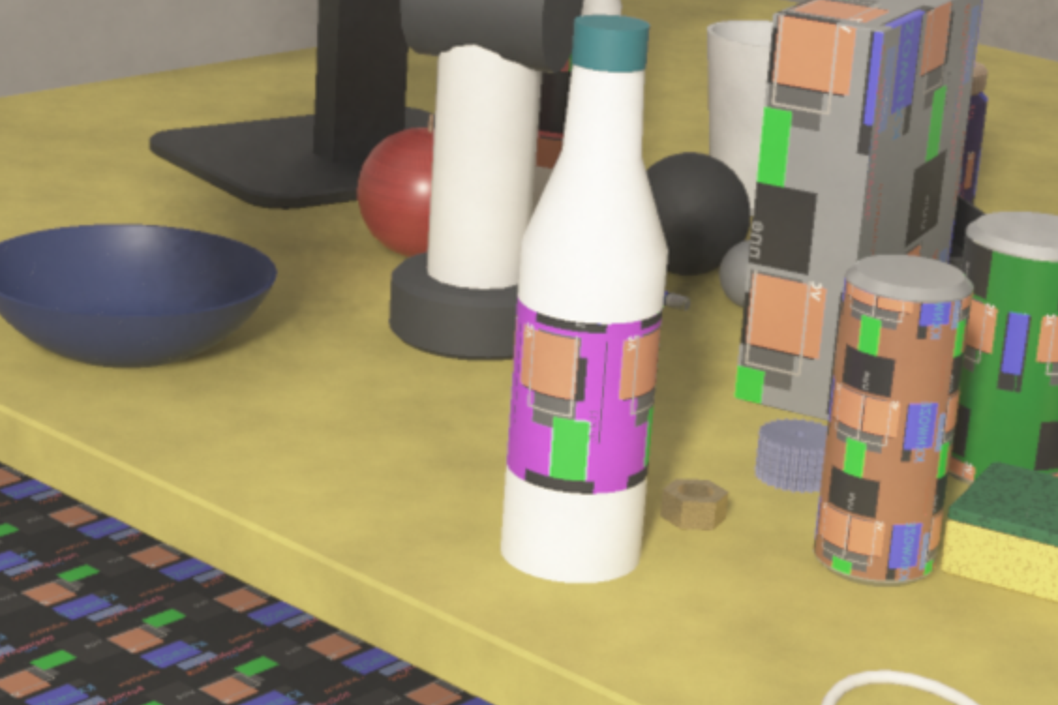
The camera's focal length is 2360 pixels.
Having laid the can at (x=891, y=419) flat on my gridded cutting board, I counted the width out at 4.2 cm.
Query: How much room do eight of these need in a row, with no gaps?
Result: 33.6 cm.
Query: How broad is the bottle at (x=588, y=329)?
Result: 4.7 cm.
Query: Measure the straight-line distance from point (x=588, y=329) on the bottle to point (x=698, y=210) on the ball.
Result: 33.4 cm.
